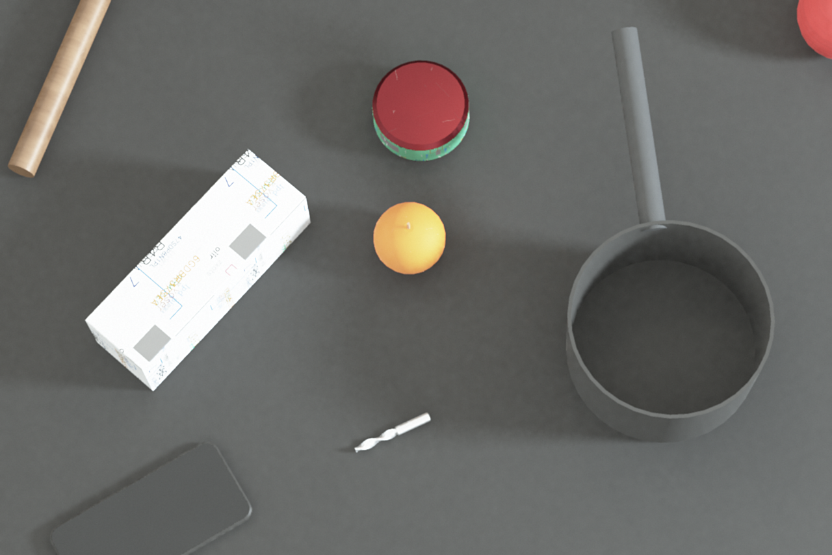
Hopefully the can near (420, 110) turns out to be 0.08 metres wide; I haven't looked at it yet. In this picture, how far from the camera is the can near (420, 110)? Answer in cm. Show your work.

Real size ≈ 8.4 cm
Endpoints: (372, 110), (468, 110)
Size in the image = 468 - 372 = 96 px
Focal length ≈ 2380 px
Depth = focal length * real size / size in the image = 2380 * 8.4 / 96 = 208.2 cm
